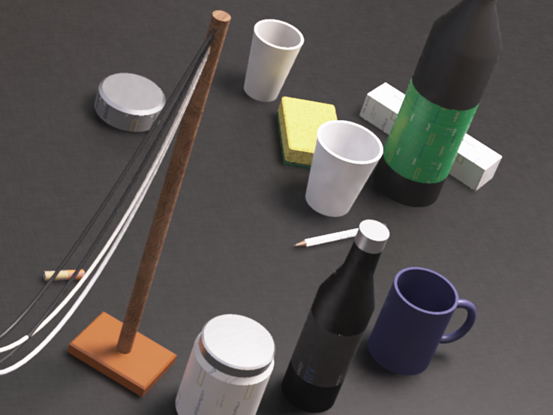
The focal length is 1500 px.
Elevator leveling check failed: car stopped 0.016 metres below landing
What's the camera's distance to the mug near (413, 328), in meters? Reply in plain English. 1.61 metres.
